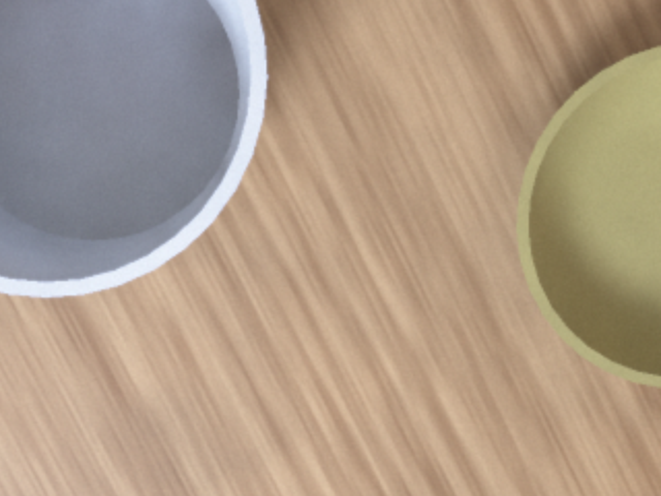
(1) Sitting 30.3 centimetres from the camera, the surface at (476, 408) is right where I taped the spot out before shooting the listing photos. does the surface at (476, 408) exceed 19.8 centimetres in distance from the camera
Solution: Yep
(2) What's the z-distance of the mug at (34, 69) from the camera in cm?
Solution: 27.5
